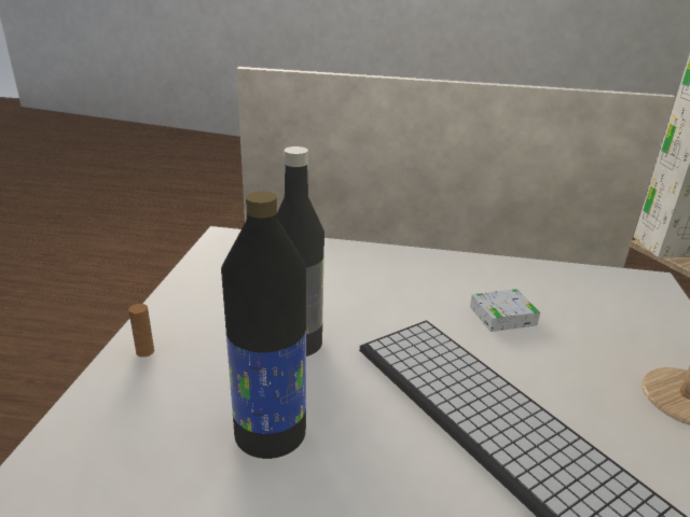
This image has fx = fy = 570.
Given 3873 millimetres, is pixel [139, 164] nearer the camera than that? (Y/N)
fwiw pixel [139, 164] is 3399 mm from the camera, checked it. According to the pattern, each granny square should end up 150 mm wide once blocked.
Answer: Y.
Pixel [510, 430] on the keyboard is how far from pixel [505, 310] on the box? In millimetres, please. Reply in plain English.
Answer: I get 209 millimetres.
